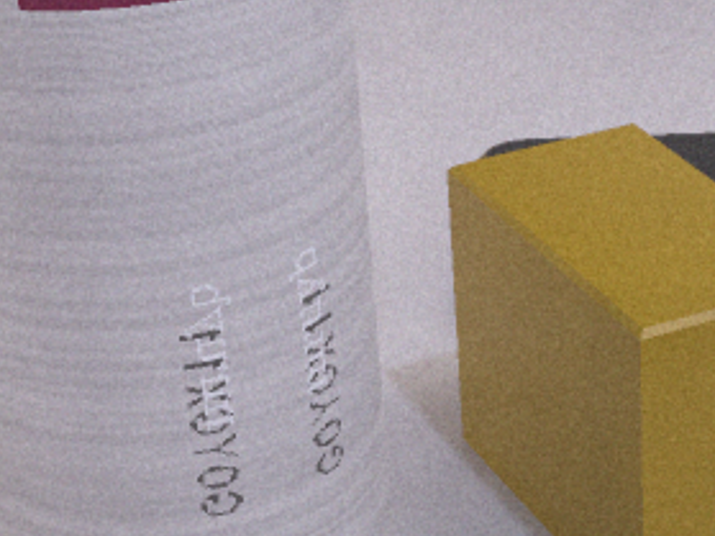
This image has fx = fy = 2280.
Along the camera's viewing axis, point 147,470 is 27.1 cm out.
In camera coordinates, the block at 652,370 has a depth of 29 cm.
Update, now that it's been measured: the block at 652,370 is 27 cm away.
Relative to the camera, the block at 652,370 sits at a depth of 27 cm.
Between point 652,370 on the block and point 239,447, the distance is 5.1 cm.
